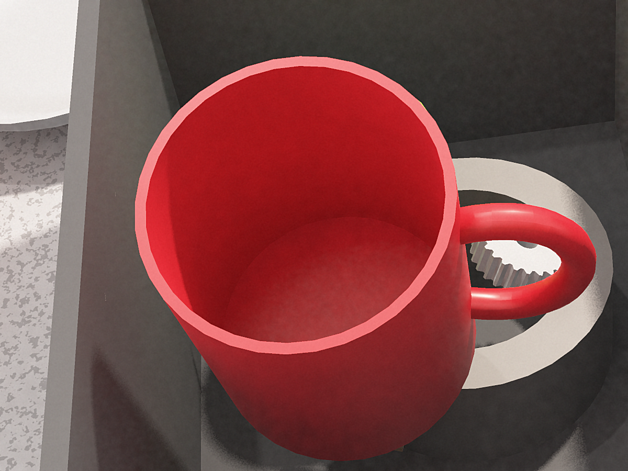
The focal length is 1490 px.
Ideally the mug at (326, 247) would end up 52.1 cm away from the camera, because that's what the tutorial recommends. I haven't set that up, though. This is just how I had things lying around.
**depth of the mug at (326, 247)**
Around 49.6 cm.

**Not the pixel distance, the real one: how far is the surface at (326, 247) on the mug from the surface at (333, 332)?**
Around 3 cm.

